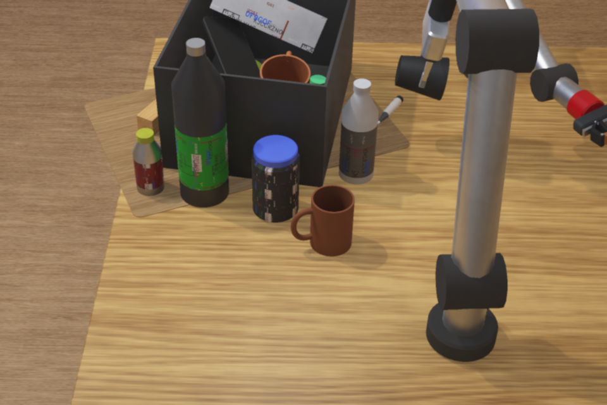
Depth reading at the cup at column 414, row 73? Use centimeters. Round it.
Approx. 176 cm.
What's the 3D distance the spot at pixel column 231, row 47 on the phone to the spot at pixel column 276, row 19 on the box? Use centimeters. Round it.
Approx. 10 cm.
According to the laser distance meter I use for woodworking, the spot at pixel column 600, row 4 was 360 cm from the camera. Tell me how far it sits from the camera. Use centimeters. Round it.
360 cm.
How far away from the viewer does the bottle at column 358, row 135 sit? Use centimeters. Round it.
Approx. 171 cm.
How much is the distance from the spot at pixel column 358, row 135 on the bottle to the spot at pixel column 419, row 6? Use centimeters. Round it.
Approx. 197 cm.
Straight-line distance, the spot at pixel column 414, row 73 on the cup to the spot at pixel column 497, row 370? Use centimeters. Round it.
Approx. 57 cm.
